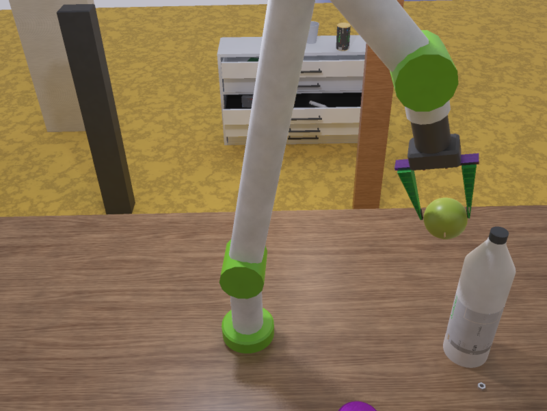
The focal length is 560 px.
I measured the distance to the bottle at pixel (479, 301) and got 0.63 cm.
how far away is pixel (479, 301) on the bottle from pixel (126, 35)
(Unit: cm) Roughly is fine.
About 412 cm, straight-line.
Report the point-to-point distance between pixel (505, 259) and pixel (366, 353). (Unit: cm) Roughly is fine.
Looks like 34 cm.
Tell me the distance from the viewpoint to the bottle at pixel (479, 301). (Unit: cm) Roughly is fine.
Roughly 100 cm. The 0.63 cm figure must have the wrong number or unit.
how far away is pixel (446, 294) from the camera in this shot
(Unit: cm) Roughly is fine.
The depth is 126 cm.
